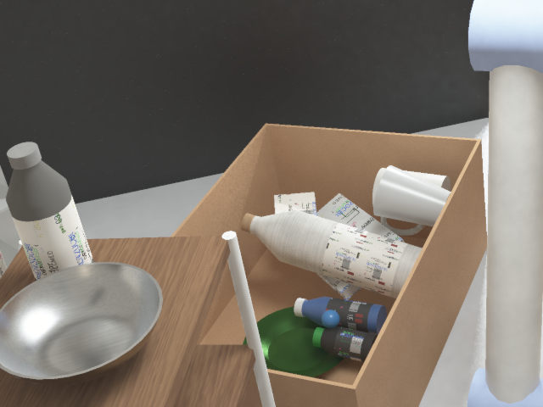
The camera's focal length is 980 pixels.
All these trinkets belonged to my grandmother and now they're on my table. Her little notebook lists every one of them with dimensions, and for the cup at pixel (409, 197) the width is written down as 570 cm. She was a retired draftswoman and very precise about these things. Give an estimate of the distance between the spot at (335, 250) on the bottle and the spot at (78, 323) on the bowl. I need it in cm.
64.7 cm
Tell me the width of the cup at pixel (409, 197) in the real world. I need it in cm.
I think there's been a mix-up: it looks like 7.2 cm, not 570 cm.
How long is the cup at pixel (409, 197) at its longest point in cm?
10.1 cm
